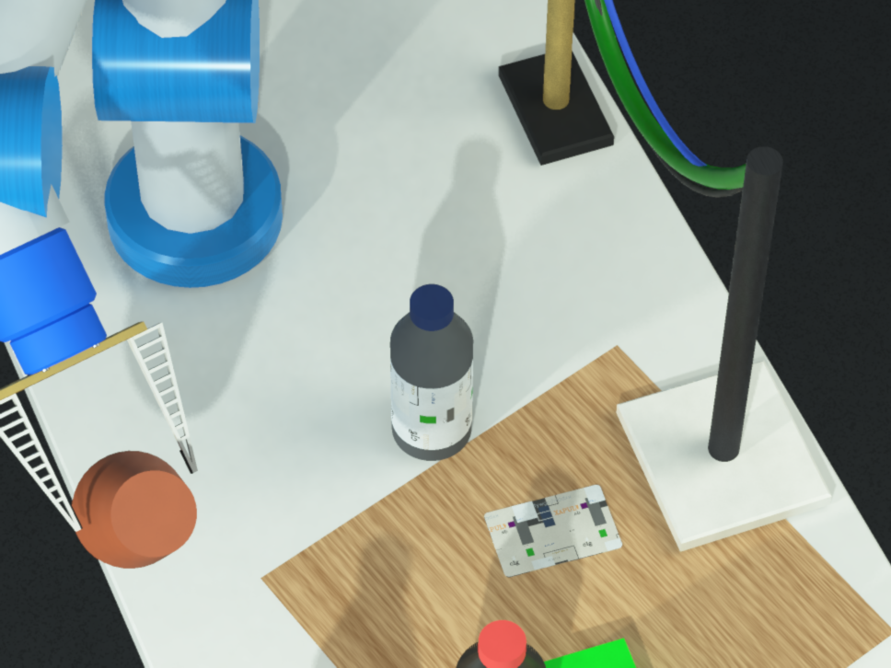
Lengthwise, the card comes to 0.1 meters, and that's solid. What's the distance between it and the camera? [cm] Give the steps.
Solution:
True span = 10.0 cm (given)
Edge pixels: (494, 545), (610, 515)
Span in pixels = √((610 − 494)² + (545 − 515)²) = 120 px
Focal length ≈ 3100 px
Depth = focal length × true span ÷ span in pixels = 3100 × 10.0 ÷ 120 = 258.3 cm
